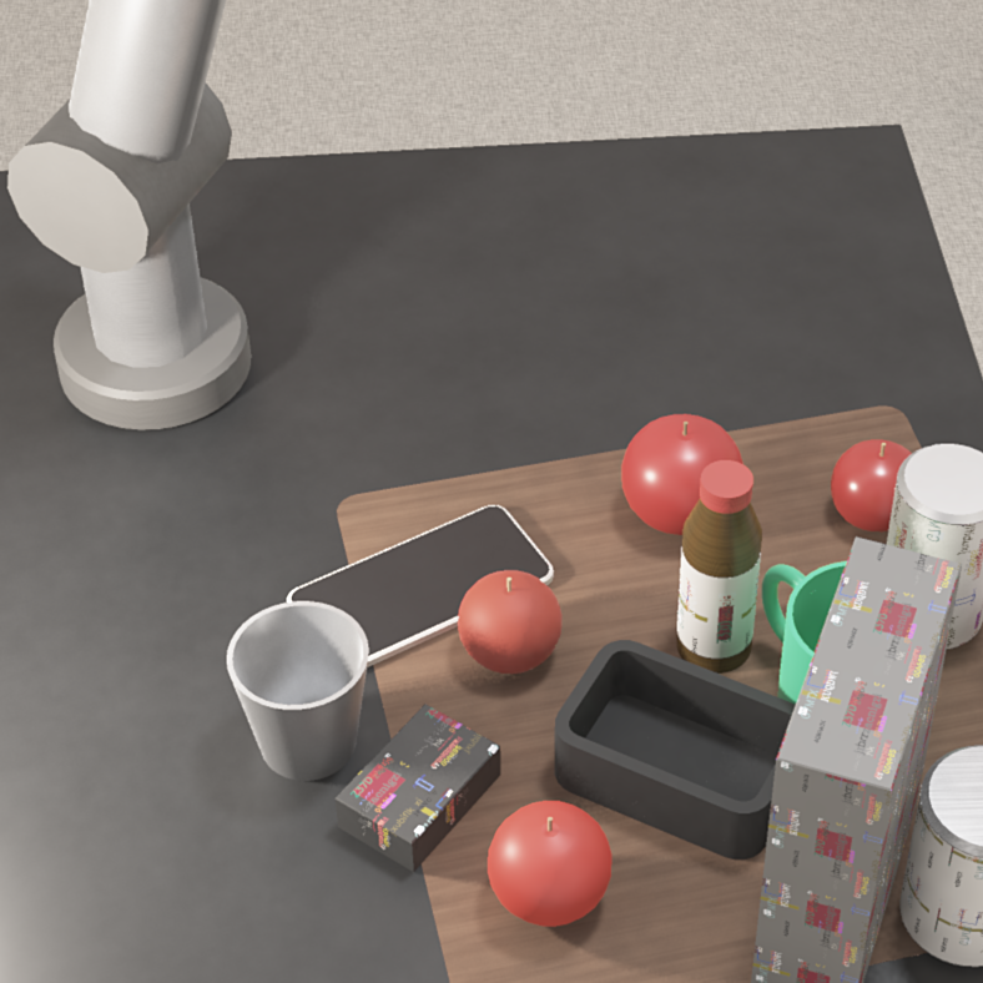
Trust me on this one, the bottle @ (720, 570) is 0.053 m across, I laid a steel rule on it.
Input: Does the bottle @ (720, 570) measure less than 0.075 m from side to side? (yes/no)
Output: yes
